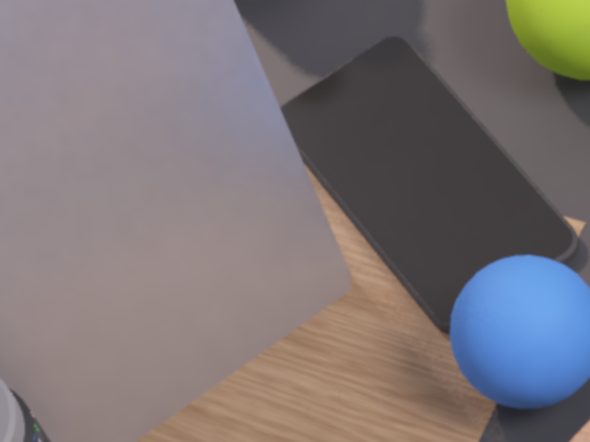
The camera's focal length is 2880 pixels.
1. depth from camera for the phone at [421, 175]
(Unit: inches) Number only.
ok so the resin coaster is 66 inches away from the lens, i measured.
52.8
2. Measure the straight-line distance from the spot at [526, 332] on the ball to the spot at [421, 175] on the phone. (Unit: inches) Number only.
5.7
